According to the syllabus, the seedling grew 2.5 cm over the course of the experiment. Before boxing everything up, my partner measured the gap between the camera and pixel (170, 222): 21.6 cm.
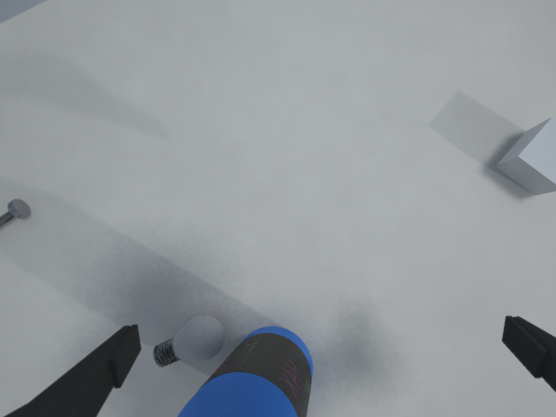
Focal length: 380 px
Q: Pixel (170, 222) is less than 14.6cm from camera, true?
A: No.
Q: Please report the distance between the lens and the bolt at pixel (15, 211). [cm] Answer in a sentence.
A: The depth is 21.8cm.
